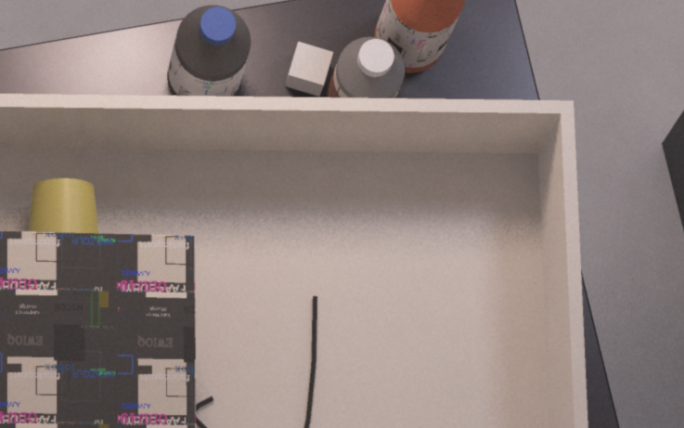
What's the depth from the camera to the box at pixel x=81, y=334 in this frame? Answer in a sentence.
I'd estimate 3.3 m.
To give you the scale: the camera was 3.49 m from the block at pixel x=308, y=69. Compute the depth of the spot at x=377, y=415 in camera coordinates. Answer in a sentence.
That's 3.44 m.
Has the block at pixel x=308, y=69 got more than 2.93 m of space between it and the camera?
yep
